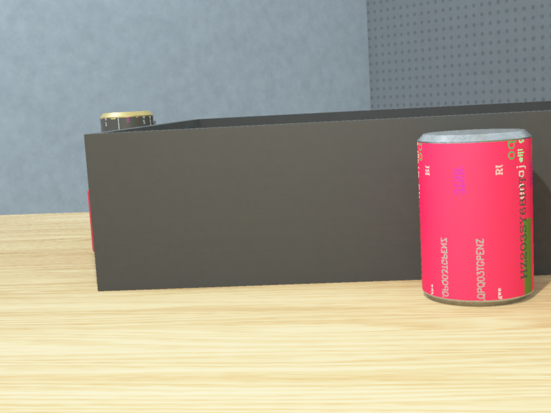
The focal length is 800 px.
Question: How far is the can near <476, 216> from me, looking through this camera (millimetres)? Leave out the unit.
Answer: 493

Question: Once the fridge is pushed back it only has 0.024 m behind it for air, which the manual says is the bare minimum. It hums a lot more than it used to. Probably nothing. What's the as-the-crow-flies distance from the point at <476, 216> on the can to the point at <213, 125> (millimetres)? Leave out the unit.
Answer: 538

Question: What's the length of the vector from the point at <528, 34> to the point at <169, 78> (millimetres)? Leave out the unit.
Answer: 1944

